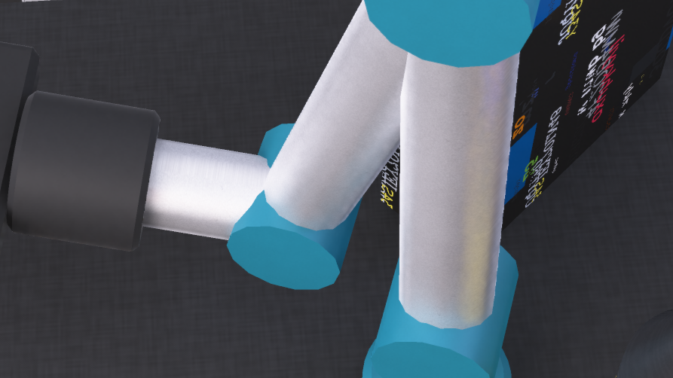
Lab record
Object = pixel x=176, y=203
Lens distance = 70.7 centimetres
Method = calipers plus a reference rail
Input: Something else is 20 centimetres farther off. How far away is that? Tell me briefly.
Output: Going by the figure you gave, it's 90.7 centimetres.
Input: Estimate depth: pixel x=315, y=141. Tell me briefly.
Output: The depth of pixel x=315, y=141 is 62.5 centimetres.
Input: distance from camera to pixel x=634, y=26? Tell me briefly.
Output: Pixel x=634, y=26 is at a depth of 77.7 centimetres.
